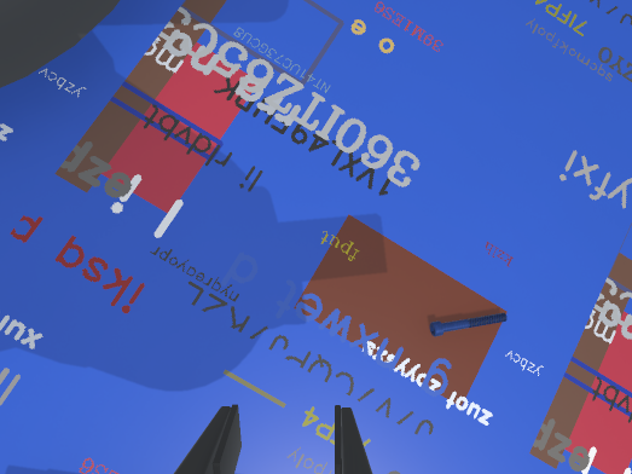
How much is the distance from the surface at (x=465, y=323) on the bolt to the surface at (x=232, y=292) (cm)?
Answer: 7.4 centimetres.
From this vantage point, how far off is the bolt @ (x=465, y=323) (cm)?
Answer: 13.5 centimetres.
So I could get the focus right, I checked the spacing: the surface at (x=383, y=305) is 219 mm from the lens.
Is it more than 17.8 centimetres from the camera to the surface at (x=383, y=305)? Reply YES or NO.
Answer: YES.
